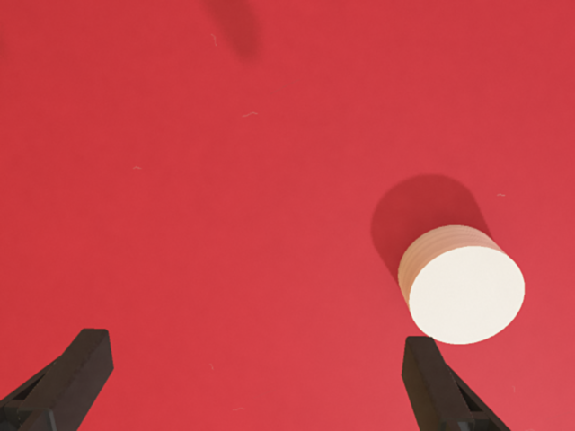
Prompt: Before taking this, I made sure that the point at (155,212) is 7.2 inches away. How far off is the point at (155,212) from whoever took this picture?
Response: 7.2 inches

